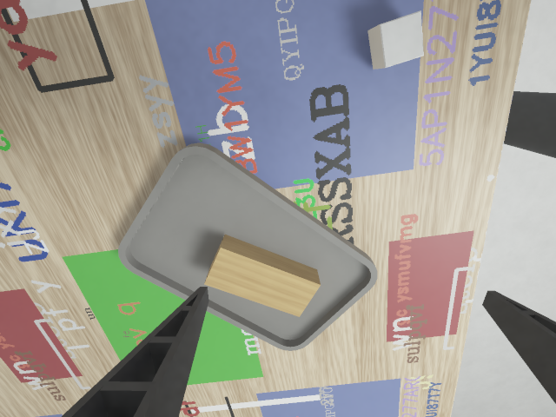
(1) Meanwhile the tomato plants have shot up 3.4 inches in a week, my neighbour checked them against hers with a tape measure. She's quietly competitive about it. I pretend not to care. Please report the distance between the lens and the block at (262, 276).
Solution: around 8.4 inches
